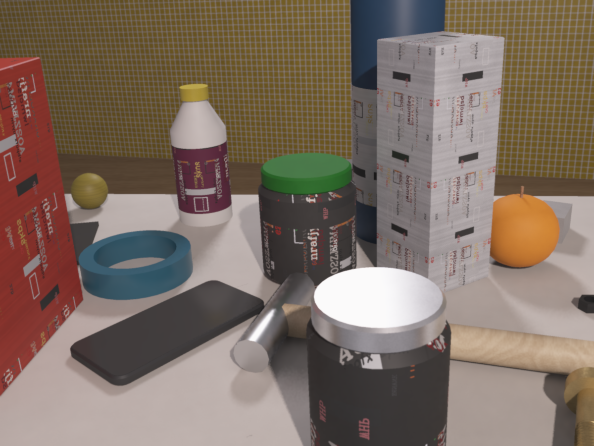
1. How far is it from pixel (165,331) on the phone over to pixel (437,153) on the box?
About 252 millimeters, straight-line.
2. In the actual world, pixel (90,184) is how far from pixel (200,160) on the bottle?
Approximately 160 millimeters.
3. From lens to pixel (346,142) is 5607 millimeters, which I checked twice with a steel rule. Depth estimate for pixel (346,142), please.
5607 millimeters, going by the figure you gave.
